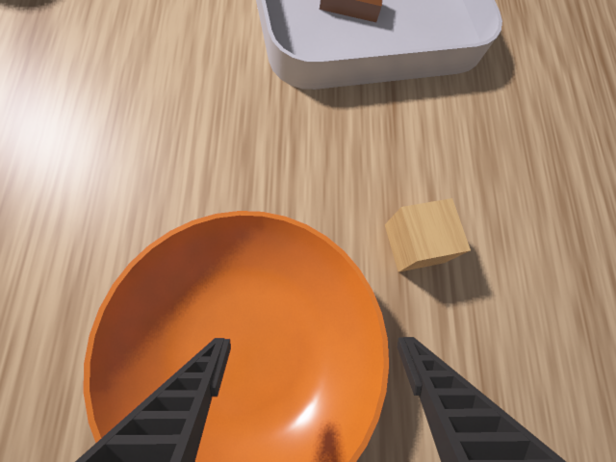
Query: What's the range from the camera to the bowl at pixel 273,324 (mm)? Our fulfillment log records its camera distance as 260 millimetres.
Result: 260
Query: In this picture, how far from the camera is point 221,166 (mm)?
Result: 300
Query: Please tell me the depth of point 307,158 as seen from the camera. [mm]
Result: 309
